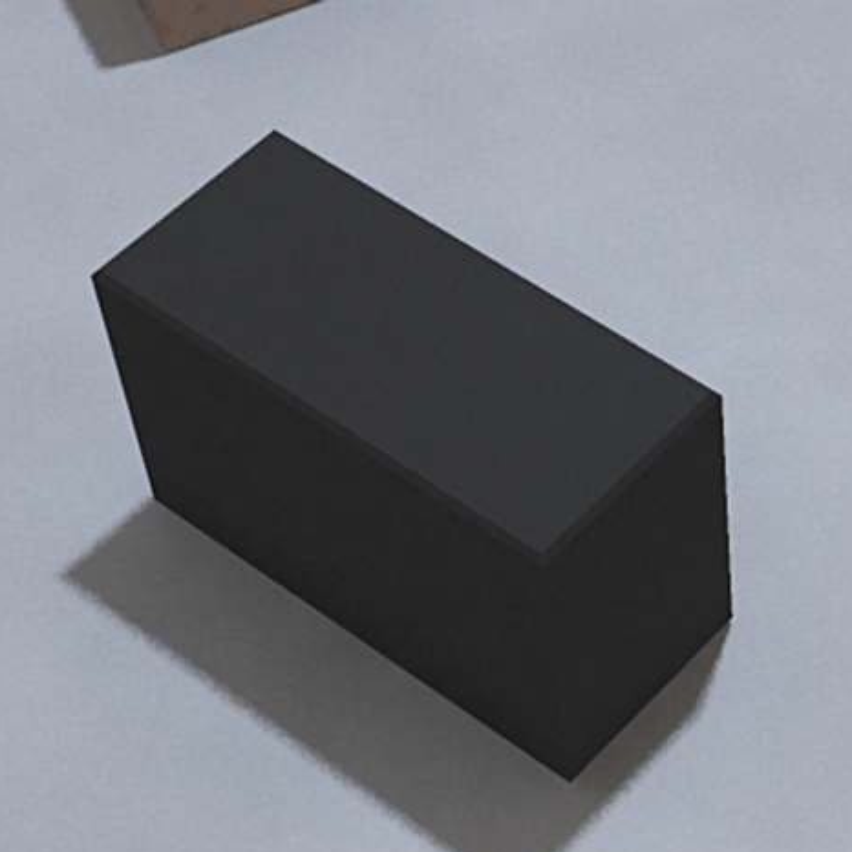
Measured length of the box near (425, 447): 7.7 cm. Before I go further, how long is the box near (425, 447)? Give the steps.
True size ≈ 7.7 cm (as stated)
No estimate is needed, so the answer is 7.7 cm.
